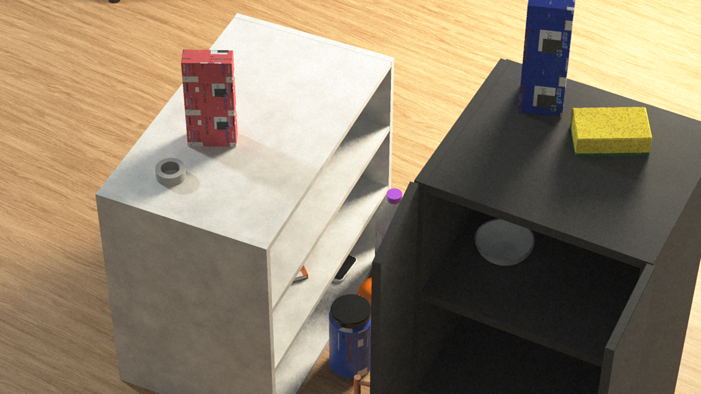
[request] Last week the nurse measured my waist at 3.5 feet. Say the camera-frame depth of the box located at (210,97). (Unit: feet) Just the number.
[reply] 10
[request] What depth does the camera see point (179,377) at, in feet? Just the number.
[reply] 10.8
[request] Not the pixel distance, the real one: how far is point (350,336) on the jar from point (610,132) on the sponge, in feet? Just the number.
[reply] 2.5
